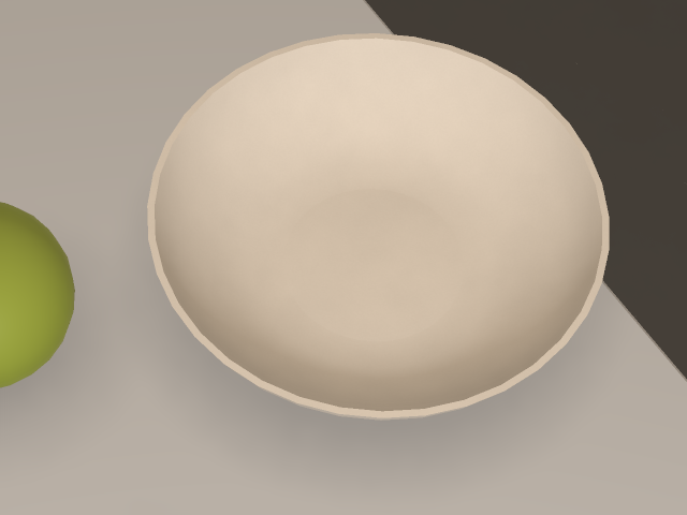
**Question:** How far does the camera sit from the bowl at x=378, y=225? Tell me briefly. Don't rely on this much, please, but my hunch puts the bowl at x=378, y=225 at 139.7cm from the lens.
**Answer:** Approximately 74.8cm.

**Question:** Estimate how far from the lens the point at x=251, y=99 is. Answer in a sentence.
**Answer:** It's 74.8cm away.

